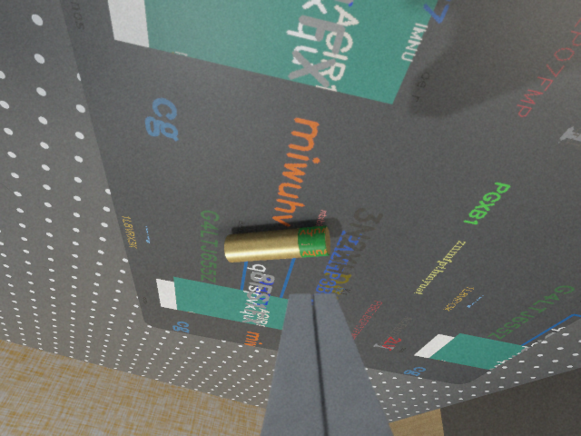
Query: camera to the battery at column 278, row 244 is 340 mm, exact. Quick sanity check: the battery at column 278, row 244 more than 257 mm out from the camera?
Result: yes
